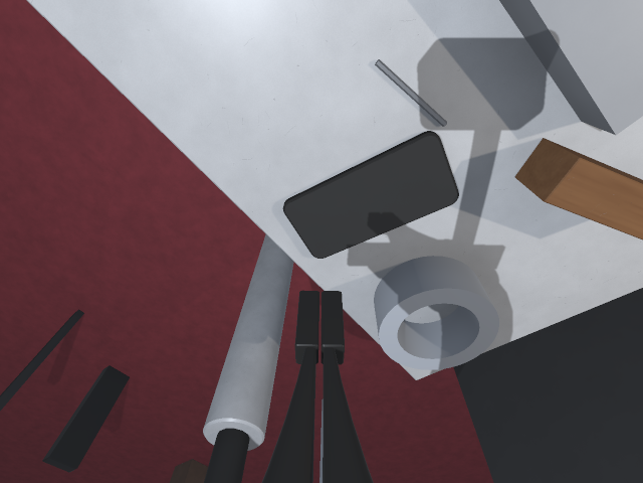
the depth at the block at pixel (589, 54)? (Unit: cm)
19.9 centimetres.
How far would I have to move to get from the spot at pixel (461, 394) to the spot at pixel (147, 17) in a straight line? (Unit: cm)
216.9 centimetres.
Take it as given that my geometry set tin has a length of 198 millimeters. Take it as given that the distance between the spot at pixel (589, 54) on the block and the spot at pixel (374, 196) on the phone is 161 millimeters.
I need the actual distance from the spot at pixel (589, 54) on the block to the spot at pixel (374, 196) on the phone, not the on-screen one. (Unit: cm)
16.1 centimetres.
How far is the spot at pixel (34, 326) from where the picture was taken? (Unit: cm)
169.9 centimetres.
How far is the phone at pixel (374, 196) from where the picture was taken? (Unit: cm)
28.6 centimetres.
